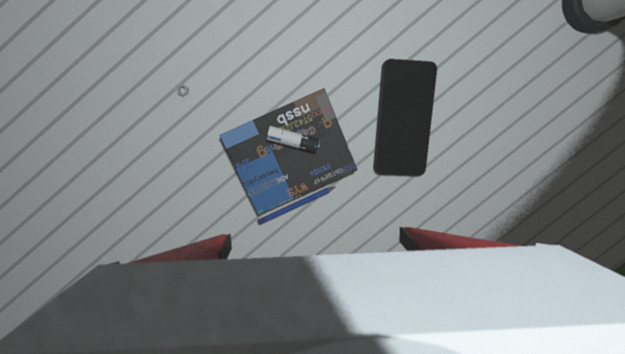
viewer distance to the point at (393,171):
449mm
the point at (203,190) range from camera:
436mm
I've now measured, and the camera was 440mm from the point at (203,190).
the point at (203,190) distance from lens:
440mm
